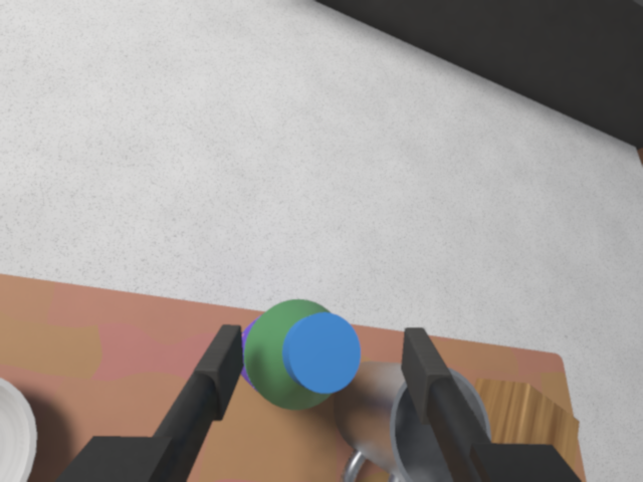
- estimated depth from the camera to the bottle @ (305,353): 11.5 cm
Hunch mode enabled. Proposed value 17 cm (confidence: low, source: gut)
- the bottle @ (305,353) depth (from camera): 11.5 cm
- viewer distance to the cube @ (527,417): 23.3 cm
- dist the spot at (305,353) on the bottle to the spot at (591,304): 44.5 cm
